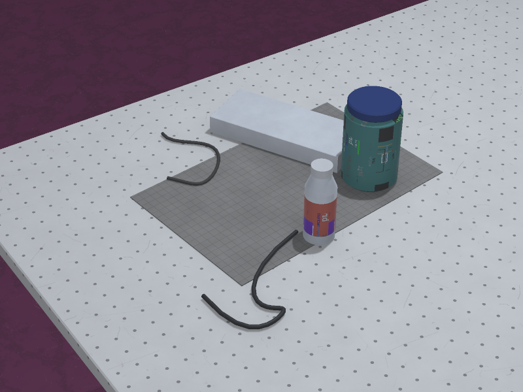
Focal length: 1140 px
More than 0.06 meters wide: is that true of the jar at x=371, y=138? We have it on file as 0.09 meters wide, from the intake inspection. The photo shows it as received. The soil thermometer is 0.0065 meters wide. Yes
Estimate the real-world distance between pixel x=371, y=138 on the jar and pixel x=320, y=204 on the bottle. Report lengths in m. 0.15 meters
